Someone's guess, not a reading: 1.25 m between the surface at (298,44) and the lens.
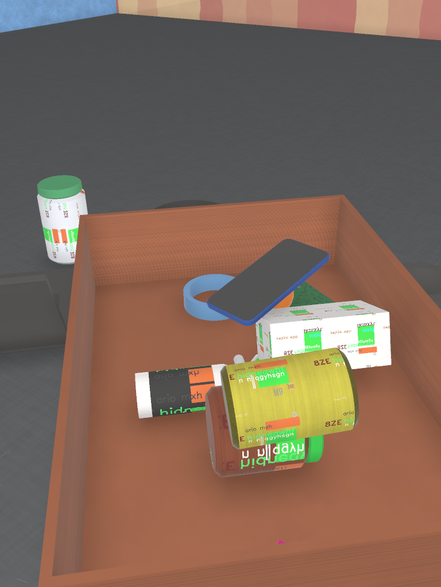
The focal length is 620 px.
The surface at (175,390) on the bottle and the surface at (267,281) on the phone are 0.18 m apart.
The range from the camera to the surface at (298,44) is 2.76 m.
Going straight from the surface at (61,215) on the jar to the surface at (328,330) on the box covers 0.49 m.
